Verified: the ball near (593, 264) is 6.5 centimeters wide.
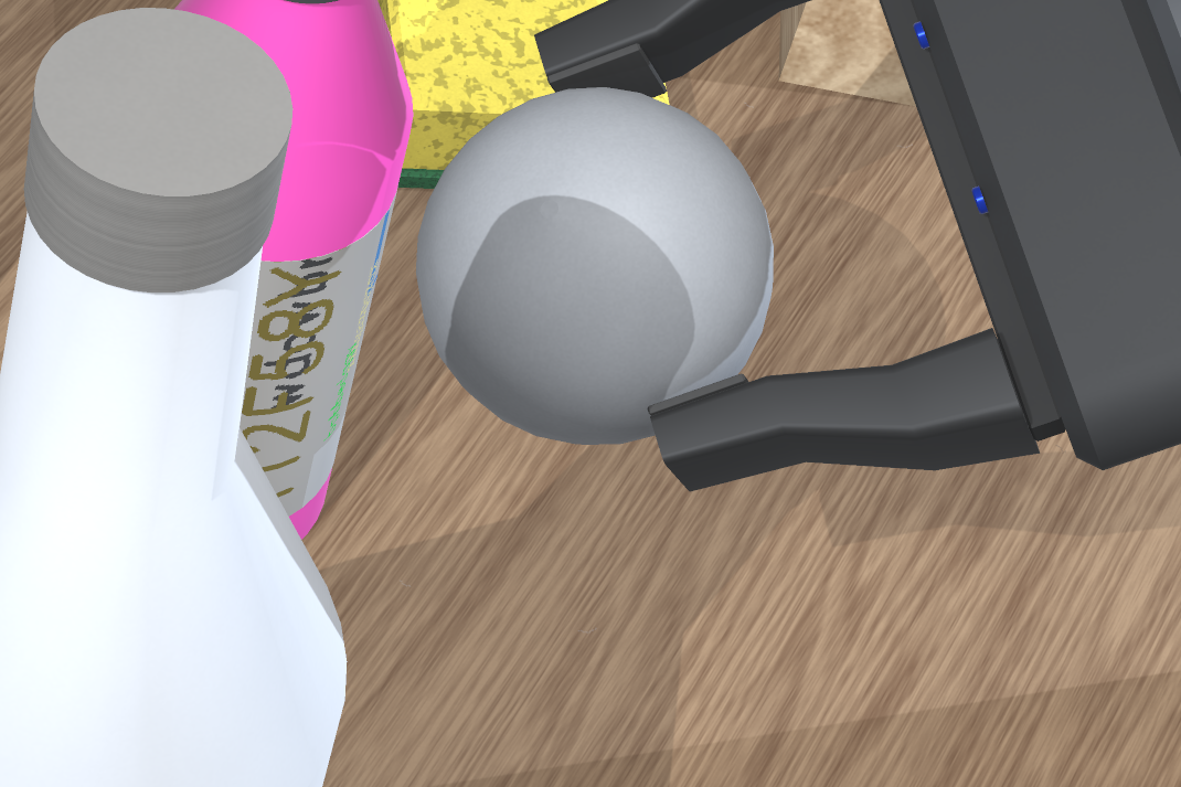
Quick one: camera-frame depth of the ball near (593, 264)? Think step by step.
Physical size = 6.5 cm (your figure)
Edge pixels: (450, 369), (736, 157)
Apparent size = √((736 − 450)² + (369 − 157)²) = 356 px
Focal length ≈ 3210 px
Depth = focal length × physical size / apparent size = 3210 × 6.5 / 356 = 58.6 cm
